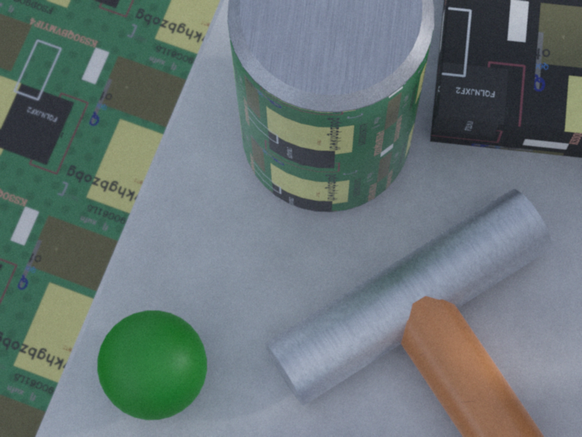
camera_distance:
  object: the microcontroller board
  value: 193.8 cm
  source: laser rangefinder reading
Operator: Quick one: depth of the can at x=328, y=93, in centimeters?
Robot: 48.6 cm
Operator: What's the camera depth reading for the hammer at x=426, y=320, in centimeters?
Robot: 56.4 cm
